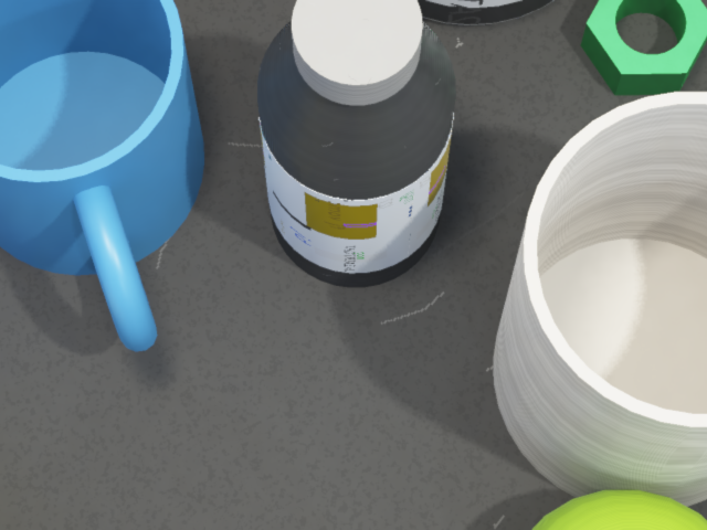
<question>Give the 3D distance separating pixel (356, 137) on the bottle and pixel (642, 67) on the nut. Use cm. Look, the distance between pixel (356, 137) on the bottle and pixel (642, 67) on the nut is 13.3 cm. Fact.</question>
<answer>13.3 cm</answer>
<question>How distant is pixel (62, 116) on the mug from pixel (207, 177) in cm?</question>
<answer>4.6 cm</answer>
